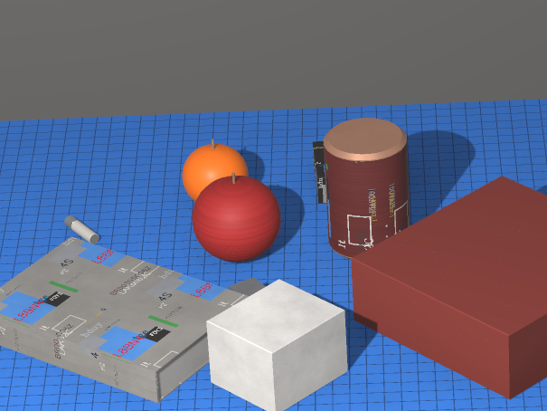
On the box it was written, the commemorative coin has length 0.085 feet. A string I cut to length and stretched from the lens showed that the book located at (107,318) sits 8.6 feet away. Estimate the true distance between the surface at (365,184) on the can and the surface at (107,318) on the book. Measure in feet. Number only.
0.9
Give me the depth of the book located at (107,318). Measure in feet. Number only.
8.6
